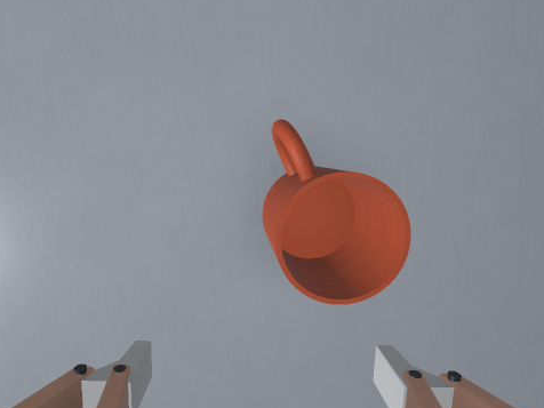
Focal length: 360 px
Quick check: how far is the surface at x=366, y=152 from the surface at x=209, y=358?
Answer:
0.204 m
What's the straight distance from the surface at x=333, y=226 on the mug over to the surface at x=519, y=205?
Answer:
0.148 m
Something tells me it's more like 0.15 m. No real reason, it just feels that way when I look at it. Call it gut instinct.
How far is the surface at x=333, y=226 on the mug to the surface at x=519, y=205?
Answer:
0.148 m
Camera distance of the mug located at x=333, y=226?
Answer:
0.277 m
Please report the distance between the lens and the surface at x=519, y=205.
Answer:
0.296 m
